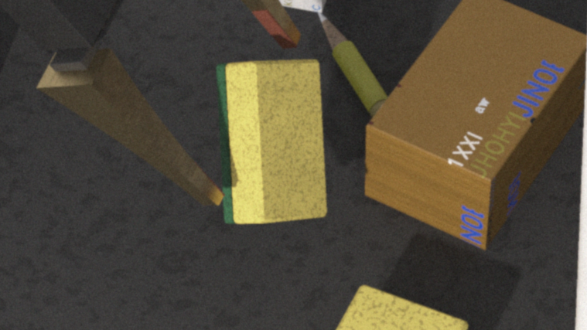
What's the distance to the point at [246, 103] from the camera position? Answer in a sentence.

The point at [246, 103] has a depth from the camera of 133cm.

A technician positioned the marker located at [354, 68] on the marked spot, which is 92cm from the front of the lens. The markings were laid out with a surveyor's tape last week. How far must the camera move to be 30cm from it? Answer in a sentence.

That would be 62cm.

